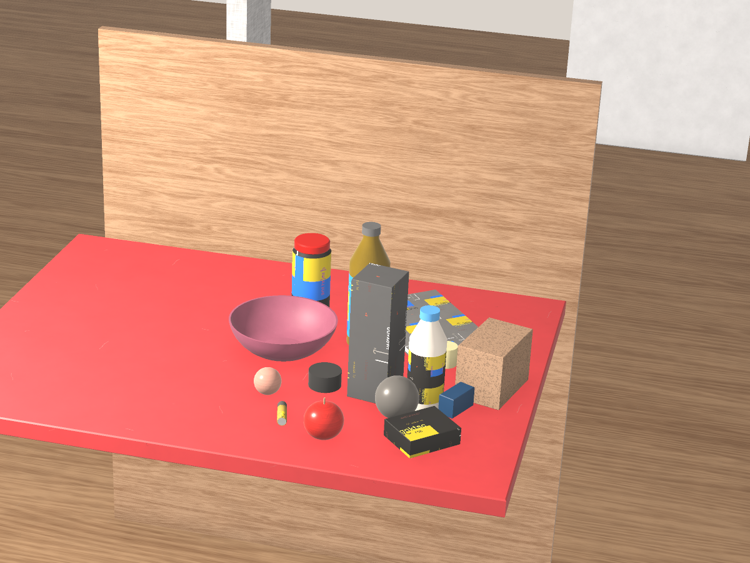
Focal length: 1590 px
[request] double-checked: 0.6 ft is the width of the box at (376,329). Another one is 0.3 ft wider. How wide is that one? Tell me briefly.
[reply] That would be 0.9 ft.
